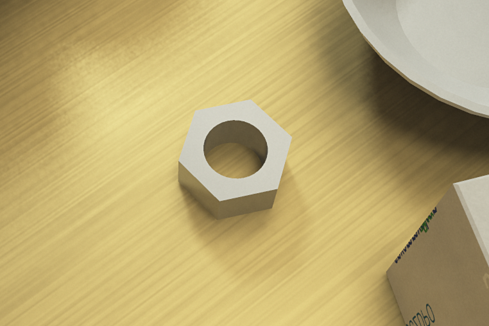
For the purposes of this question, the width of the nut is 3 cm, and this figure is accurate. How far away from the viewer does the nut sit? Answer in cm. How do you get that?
True span ≈ 3.0 cm (as stated)
Endpoints: (183, 145), (281, 173)
Span in pixels = √((281 - 183)² + (173 - 145)²) = 102 px
Focal length ≈ 870 px
Distance from the camera = focal length · true span / span in pixels = 870 · 3.0 / 102 = 25.6 cm
